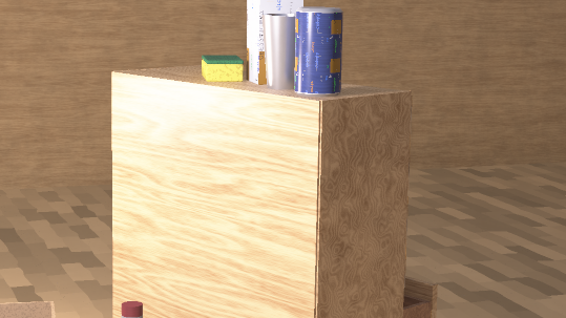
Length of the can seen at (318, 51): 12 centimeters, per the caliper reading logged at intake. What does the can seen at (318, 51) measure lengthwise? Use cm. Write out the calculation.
Physical span ≈ 12.0 cm, as given
Answer: 12.0 cm
